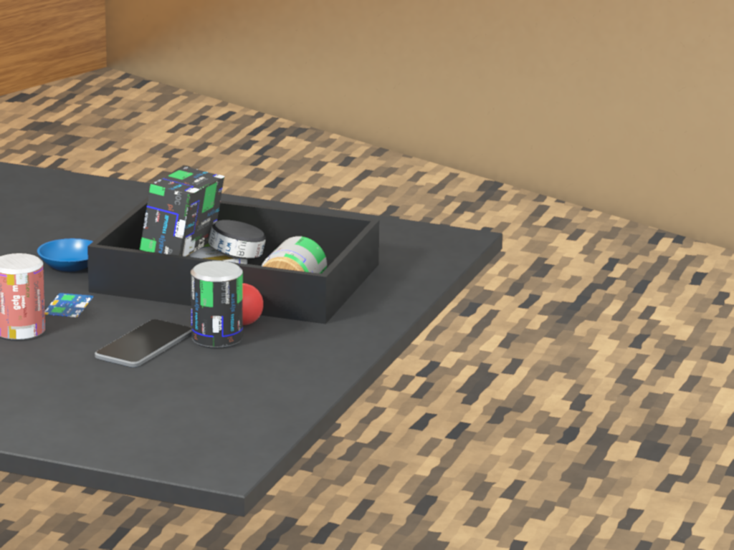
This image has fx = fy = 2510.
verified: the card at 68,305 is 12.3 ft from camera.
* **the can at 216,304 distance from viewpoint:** 11.7 ft
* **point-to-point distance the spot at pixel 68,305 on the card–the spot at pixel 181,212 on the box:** 0.7 ft
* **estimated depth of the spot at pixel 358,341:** 11.9 ft
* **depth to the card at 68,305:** 12.3 ft
